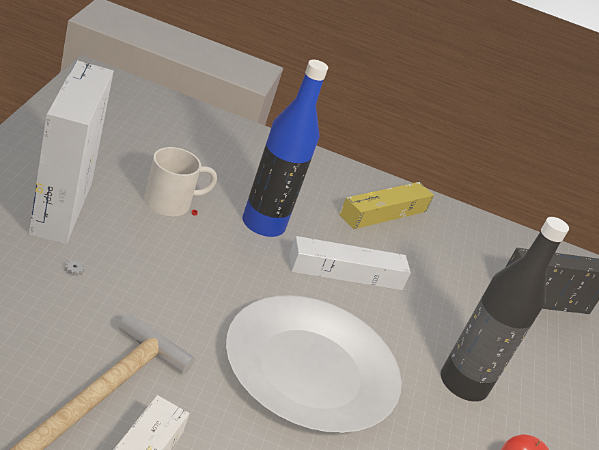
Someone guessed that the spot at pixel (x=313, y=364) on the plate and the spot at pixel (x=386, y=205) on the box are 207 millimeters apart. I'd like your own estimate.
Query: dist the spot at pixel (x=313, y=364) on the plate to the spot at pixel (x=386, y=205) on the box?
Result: around 410 millimeters
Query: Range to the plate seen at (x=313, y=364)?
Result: around 1275 millimeters
